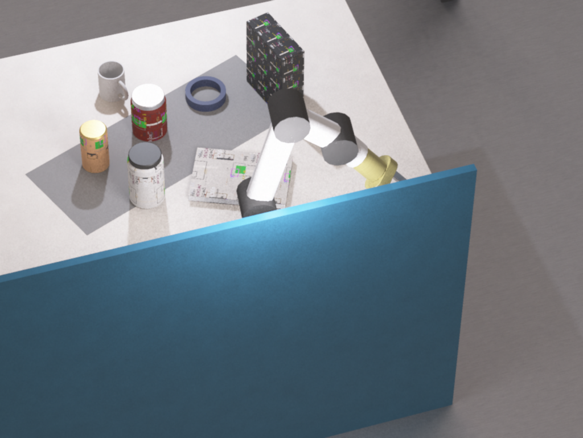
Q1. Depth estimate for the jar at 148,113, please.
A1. ~17.1 ft

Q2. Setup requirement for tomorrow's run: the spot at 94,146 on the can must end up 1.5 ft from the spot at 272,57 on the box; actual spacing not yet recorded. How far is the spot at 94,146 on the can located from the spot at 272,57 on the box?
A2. ~1.6 ft

